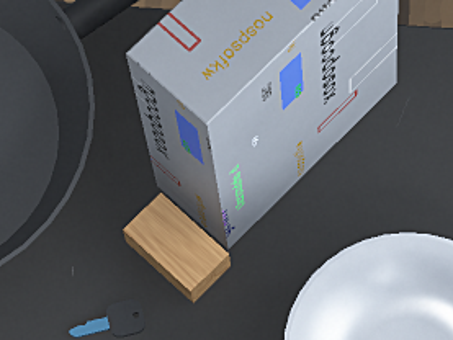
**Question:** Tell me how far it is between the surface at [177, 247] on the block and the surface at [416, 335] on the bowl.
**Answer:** About 0.5 feet

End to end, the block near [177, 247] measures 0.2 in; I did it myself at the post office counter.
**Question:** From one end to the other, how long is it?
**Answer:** About 0.2 feet, going by the photo. Is 0.2 in a typo?

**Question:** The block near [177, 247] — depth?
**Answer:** About 4.9 feet

